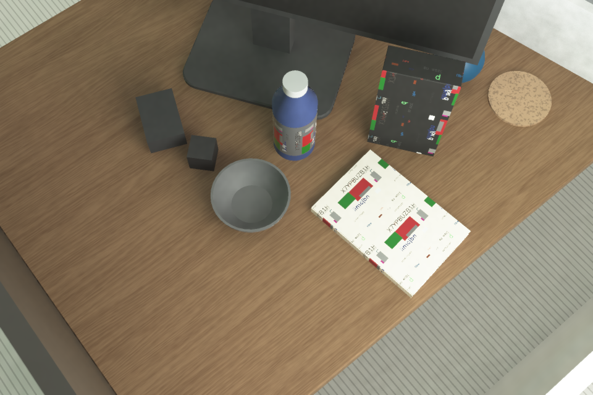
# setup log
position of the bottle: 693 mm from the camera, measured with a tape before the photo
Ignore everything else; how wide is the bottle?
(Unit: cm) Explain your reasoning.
Depth = 69.3 cm (as stated)
Opposite edges: (272, 115), (316, 115)
Apparent size = 316 - 272 = 44 px
Focal length ~ 740 px
Real size = depth * apparent size / focal length = 69.3 * 44 / 740 = 4.1 cm
